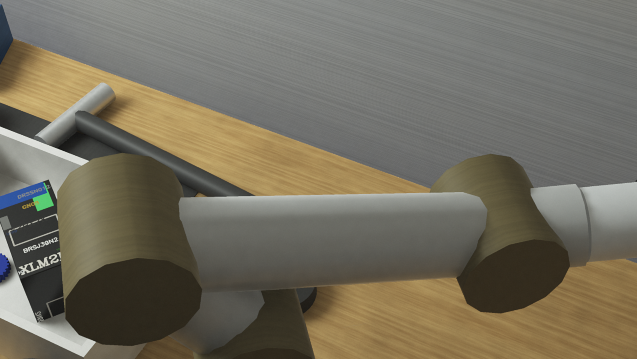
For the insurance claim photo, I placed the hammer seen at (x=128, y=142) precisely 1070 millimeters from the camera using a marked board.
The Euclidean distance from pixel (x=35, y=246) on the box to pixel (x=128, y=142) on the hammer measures 189 millimeters.
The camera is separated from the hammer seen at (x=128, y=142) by 1070 millimeters.
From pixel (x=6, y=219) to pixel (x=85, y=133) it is 184 millimeters.
